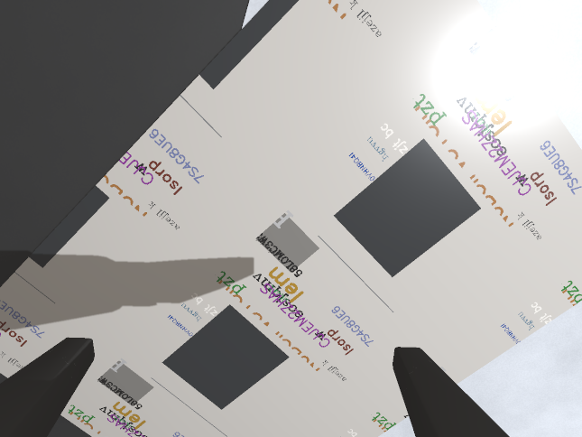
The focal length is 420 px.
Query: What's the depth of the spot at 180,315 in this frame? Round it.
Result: 22 cm
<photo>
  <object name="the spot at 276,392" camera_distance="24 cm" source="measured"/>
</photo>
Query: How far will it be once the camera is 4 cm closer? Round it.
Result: 20 cm
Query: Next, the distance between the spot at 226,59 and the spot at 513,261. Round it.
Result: 17 cm
